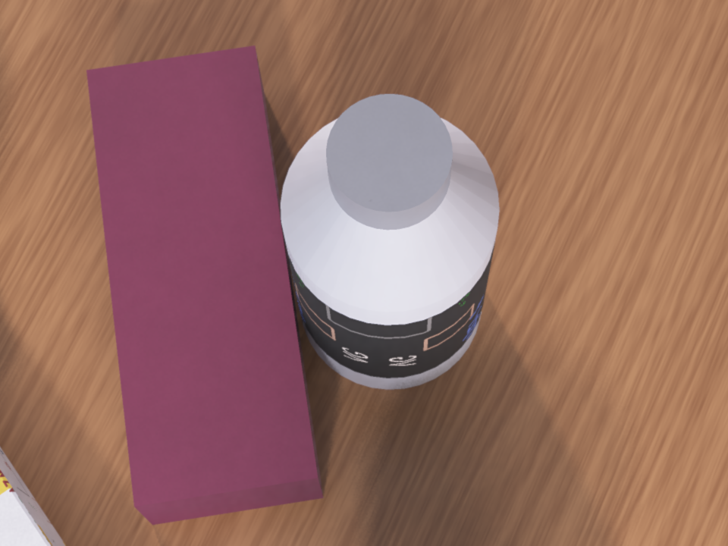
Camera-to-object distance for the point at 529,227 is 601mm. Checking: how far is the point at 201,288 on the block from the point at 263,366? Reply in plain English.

The segment joining the point at 201,288 on the block and the point at 263,366 has a length of 36mm.

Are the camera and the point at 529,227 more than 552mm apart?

yes

